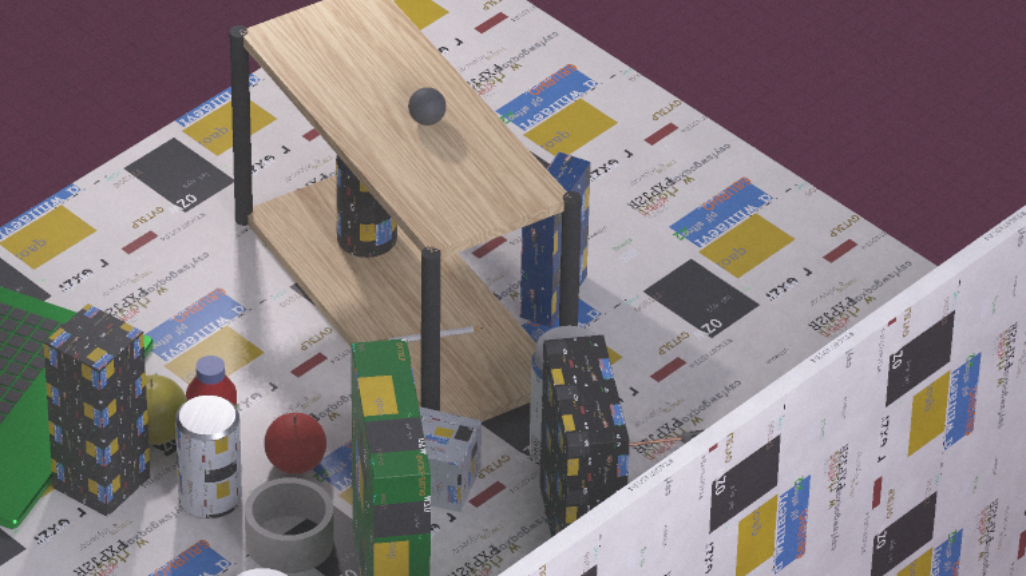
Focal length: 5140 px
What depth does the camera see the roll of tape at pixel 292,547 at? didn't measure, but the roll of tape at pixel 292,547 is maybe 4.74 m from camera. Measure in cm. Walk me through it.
True size ≈ 8.9 cm
Opposite edges: (245, 525), (332, 525)
Size in the image = 332 - 245 = 87 px
Depth = focal length · true size / size in the image = 5140 · 8.9 / 87 = 525.8 cm
